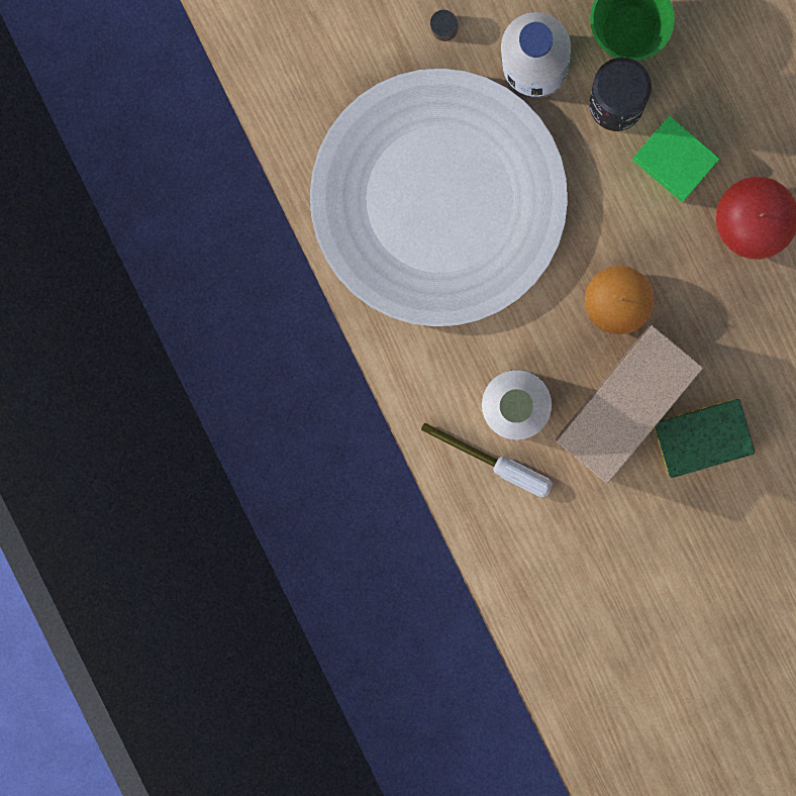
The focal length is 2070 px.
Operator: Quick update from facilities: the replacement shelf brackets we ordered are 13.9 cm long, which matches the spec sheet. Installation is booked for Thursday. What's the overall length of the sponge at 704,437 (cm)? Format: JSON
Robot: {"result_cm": 9}
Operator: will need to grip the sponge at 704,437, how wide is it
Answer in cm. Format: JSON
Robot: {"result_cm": 6}
